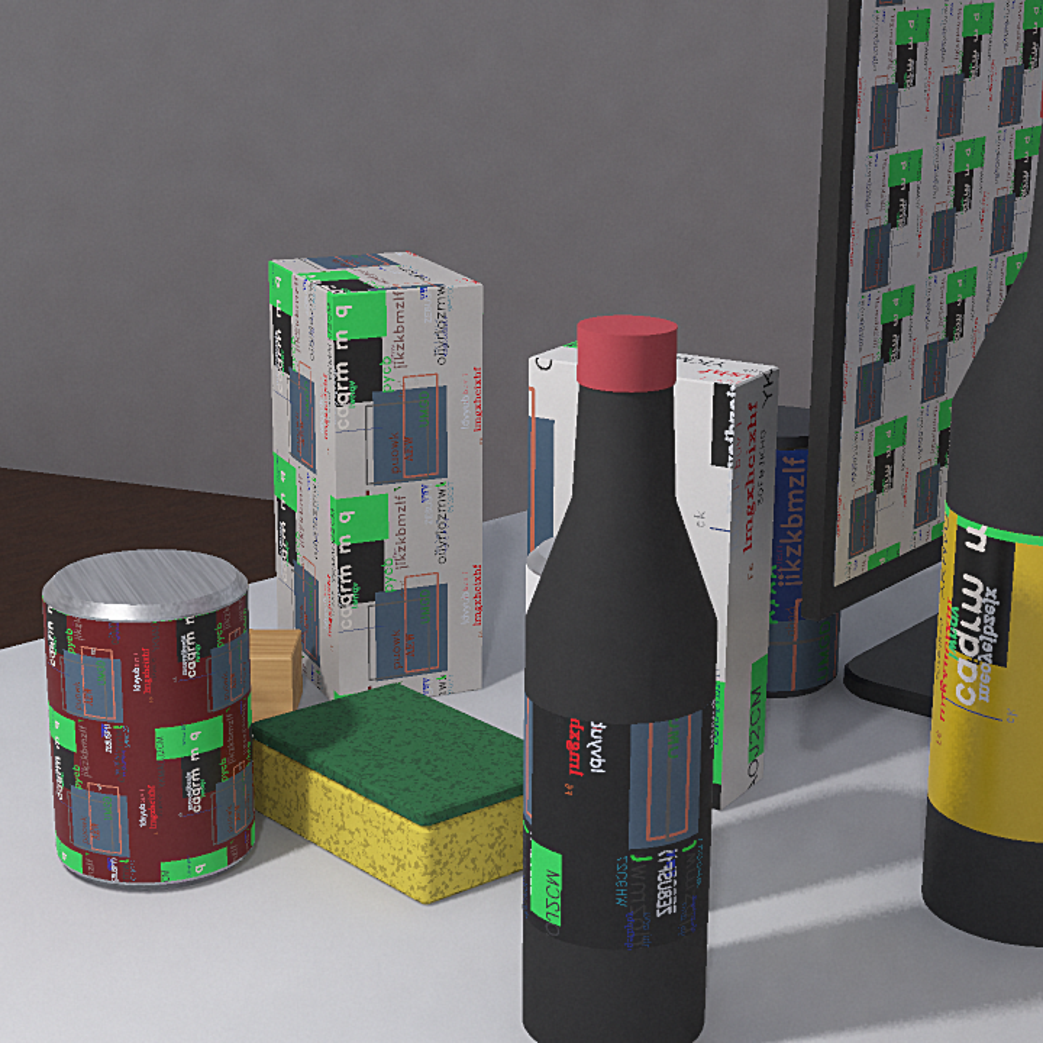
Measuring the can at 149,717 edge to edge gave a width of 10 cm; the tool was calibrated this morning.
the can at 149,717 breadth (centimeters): 10
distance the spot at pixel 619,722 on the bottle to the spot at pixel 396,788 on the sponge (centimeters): 23
